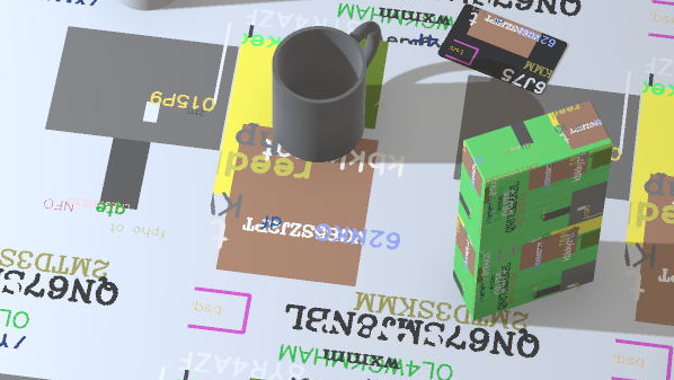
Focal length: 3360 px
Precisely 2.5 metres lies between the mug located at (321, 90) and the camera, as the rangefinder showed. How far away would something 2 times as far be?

That would be 5 metres.

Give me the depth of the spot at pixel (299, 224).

2.4 metres from the camera.

